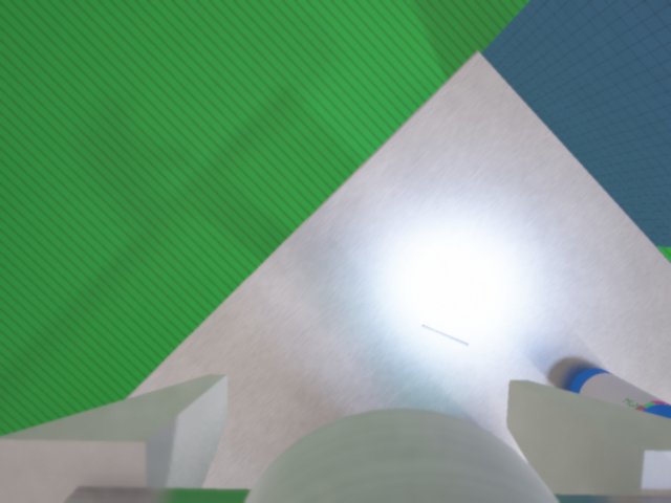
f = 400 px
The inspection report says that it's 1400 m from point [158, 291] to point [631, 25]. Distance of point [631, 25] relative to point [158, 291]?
That 1400 m doesn't fit this picture. I'd estimate 1359 mm.
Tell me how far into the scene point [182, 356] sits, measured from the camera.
422 mm.
